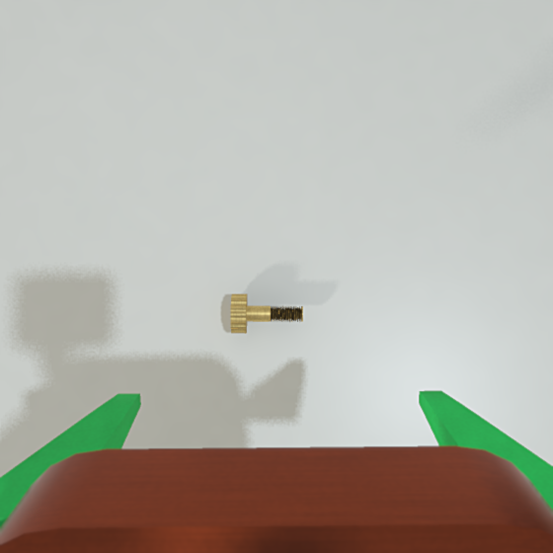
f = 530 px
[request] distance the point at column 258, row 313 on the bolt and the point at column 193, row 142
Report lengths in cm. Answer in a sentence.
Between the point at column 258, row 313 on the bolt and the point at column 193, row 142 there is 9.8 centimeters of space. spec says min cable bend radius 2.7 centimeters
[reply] A straight line from the point at column 258, row 313 on the bolt to the point at column 193, row 142 would be 9.8 centimeters long.
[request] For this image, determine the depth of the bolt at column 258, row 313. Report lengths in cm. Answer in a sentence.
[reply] Seen from the camera, the bolt at column 258, row 313 lies at a depth of 25.2 centimeters.
